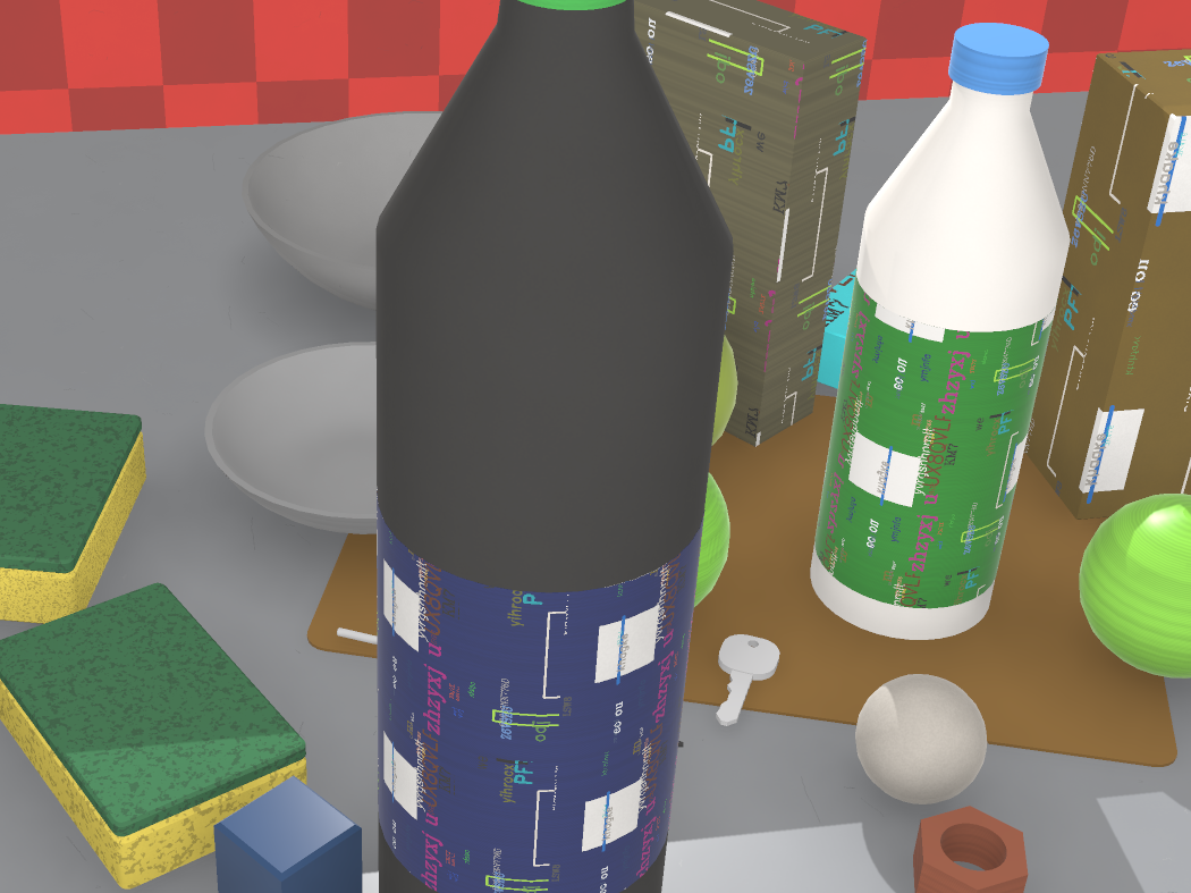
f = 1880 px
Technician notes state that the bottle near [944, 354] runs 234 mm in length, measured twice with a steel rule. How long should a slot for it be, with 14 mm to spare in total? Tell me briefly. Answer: That comes to 248 mm.
